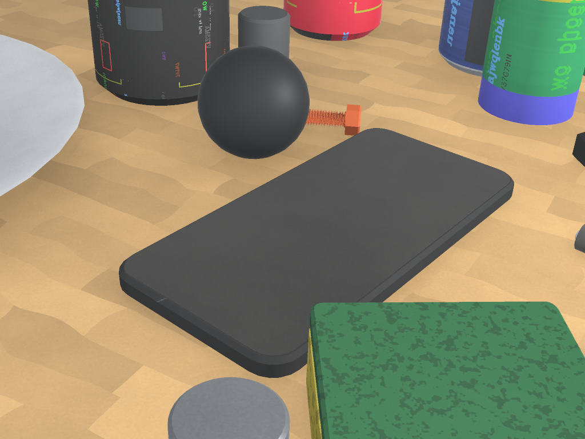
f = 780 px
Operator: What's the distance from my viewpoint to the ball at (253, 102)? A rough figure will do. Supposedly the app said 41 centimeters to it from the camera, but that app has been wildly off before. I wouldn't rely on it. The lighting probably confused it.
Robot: 31 centimeters
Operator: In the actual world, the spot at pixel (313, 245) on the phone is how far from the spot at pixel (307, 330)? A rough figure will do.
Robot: 5 centimeters
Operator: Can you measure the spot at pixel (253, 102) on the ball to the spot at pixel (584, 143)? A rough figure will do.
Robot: 15 centimeters
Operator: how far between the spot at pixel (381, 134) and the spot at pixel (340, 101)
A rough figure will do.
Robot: 6 centimeters
